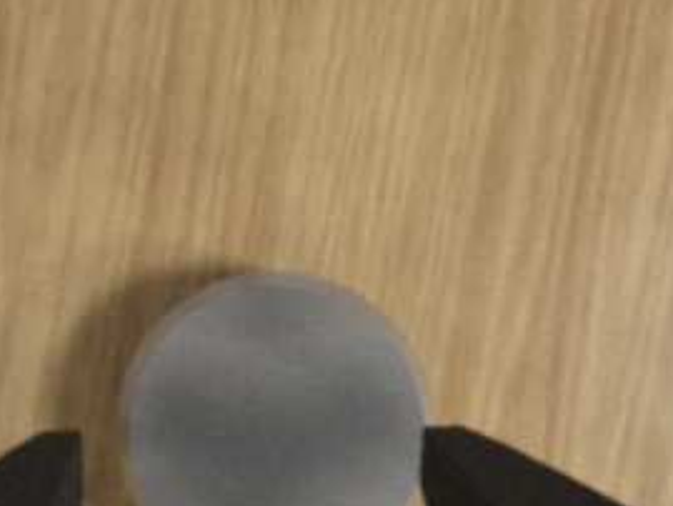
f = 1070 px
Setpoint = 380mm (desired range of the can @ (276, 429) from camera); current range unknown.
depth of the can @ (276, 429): 277mm
